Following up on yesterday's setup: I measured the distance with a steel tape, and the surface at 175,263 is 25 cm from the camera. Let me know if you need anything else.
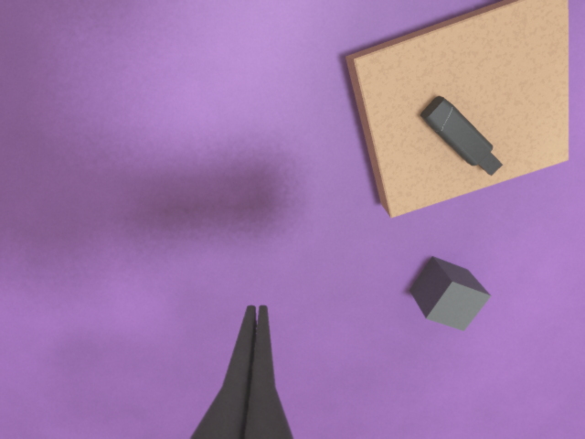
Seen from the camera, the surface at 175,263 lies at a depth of 25 cm.
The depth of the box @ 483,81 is 20 cm.
